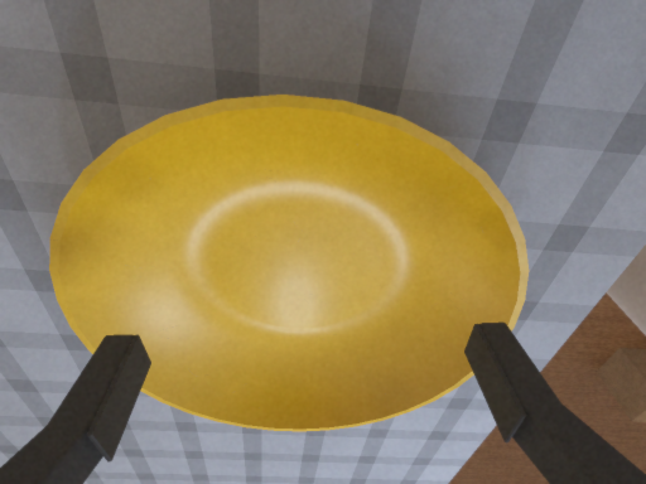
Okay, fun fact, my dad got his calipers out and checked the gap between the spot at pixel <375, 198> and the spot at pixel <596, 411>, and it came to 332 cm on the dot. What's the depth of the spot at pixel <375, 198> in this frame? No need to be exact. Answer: approximately 17 cm
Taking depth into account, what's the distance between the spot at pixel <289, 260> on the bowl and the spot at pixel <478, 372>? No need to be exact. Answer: approximately 11 cm
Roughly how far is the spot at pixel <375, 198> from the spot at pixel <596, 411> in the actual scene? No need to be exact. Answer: 332 cm
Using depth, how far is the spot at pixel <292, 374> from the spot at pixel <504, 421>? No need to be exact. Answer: approximately 15 cm
